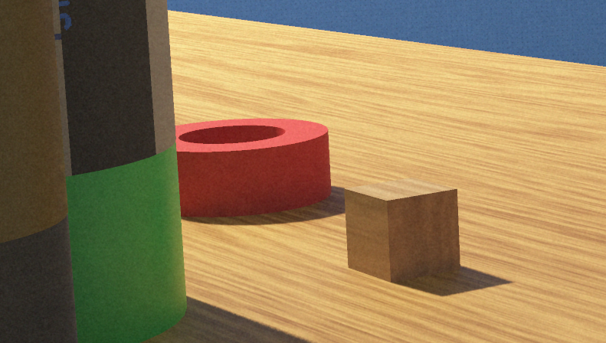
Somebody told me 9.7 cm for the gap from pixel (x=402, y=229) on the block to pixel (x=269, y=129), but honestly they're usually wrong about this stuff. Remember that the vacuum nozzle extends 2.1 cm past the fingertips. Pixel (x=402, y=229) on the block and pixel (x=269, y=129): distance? ~13 cm.
